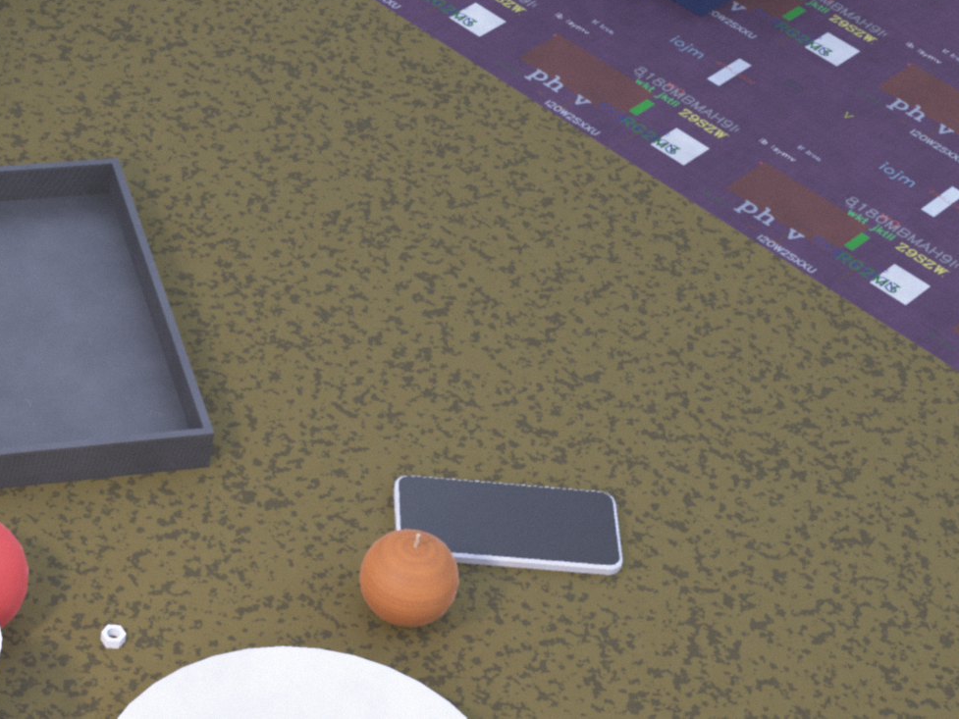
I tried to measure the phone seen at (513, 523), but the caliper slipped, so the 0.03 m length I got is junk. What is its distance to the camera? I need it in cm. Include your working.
Real span ≈ 14.7 cm
Endpoints: (394, 515), (618, 534)
Apparent span = √((618 − 394)² + (534 − 515)²) = 225 px
Focal length ≈ 2880 px
Depth = focal length × real span ÷ apparent span = 2880 × 14.7 ÷ 225 = 188.2 cm
